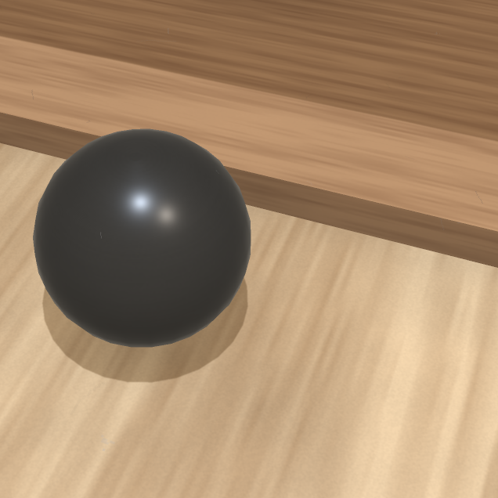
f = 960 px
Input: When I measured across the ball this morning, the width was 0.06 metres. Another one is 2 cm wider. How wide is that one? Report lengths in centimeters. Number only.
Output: 8
